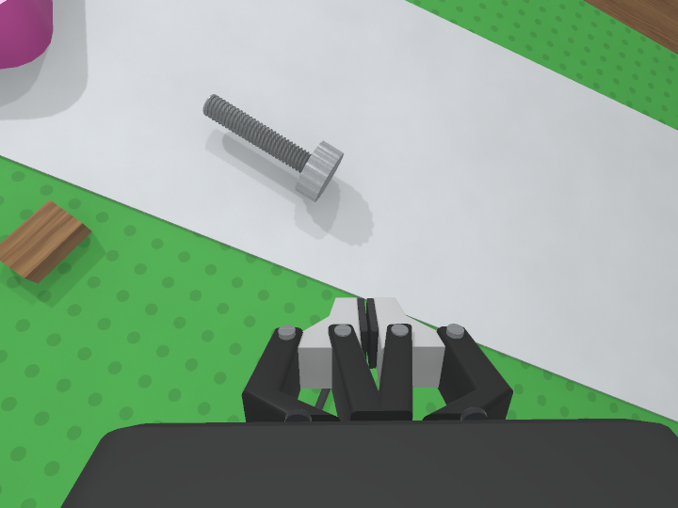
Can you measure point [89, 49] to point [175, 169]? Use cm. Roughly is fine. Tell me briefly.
Around 8 cm.
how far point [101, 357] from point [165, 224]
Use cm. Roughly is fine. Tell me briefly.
Looks like 7 cm.
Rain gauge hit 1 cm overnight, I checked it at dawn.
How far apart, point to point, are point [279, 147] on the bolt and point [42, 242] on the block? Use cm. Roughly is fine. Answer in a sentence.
The distance is about 11 cm.
